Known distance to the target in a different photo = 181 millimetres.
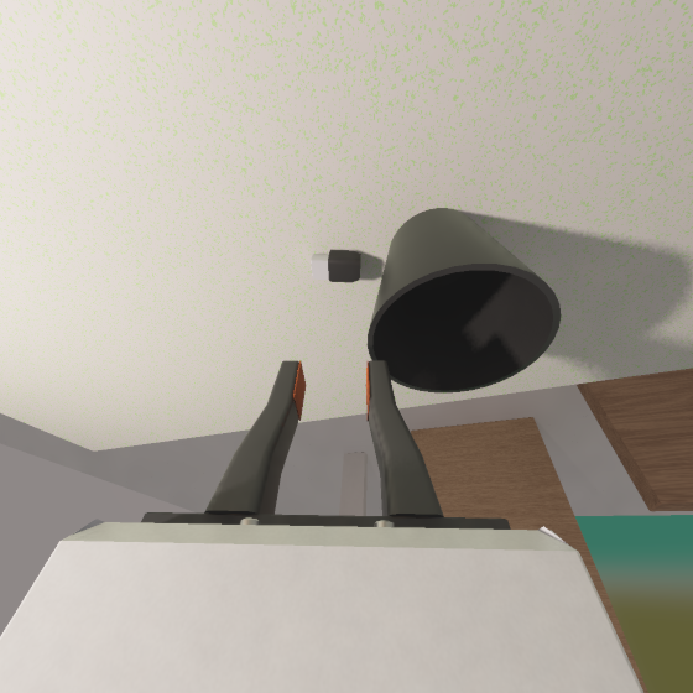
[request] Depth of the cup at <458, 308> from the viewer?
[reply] 204 millimetres.
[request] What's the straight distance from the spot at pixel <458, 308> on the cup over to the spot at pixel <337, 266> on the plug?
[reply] 93 millimetres.
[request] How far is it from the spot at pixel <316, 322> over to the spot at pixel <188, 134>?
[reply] 156 millimetres.
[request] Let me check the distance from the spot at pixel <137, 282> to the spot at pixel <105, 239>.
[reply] 40 millimetres.
